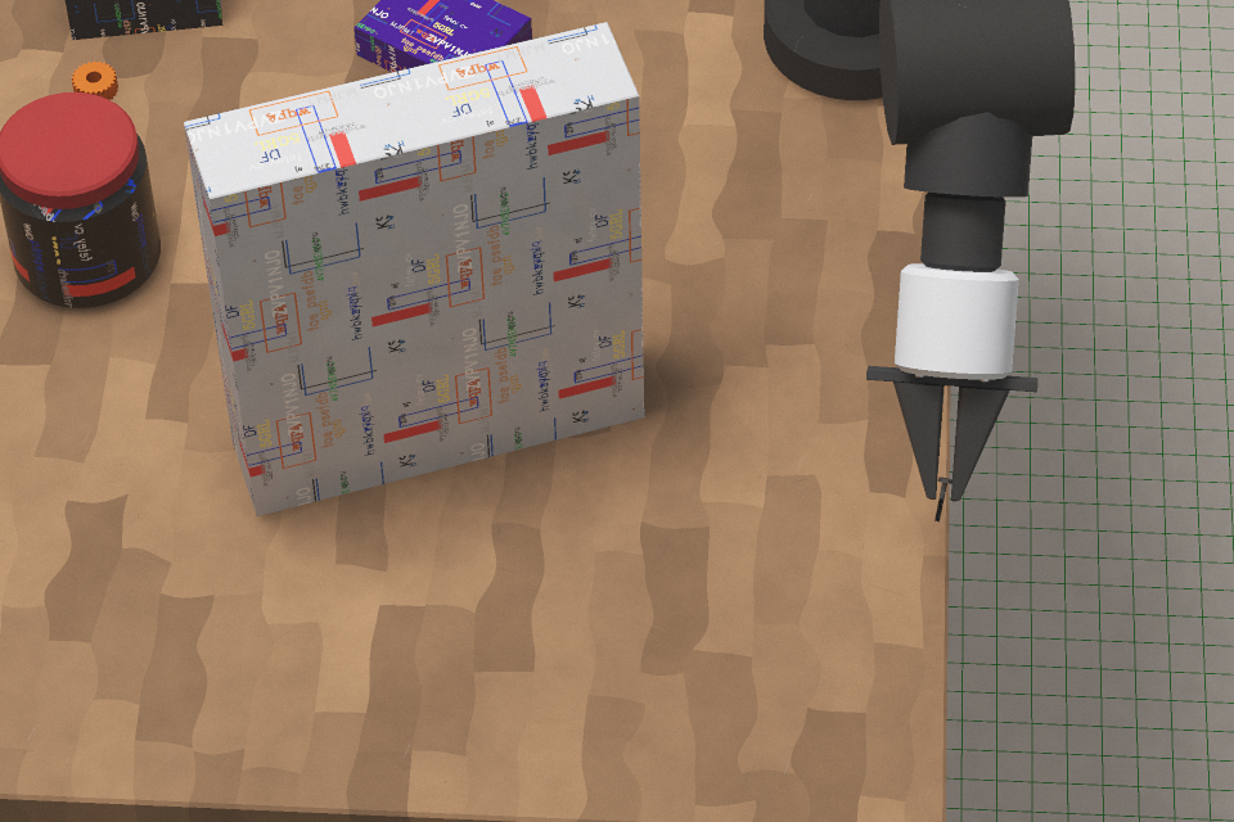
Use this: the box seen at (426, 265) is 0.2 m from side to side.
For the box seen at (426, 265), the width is 0.2 m.
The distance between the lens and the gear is 2 m.
